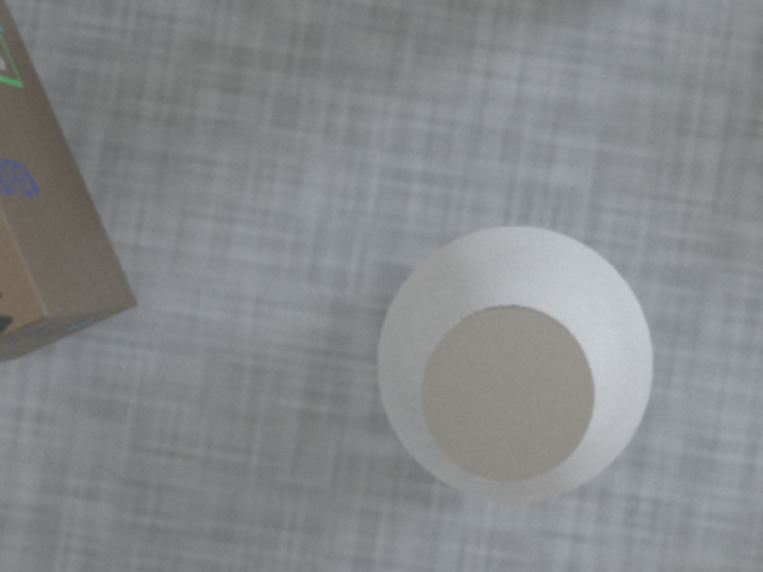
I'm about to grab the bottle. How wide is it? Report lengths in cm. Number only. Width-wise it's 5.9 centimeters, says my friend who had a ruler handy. 5.9
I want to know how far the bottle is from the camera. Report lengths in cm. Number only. 35.4
